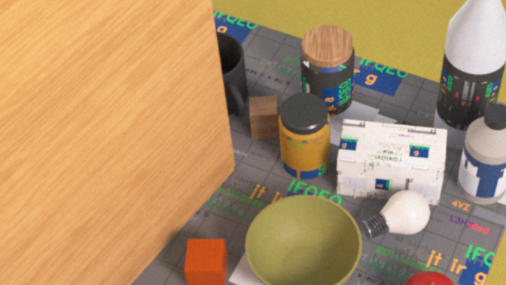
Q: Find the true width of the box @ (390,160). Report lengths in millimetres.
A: Approx. 128 millimeters
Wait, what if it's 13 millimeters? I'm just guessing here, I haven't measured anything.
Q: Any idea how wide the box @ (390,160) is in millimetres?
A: Approx. 128 millimeters
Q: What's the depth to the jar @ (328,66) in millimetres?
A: Approx. 1151 millimeters
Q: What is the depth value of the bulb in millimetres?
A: Approx. 1078 millimeters
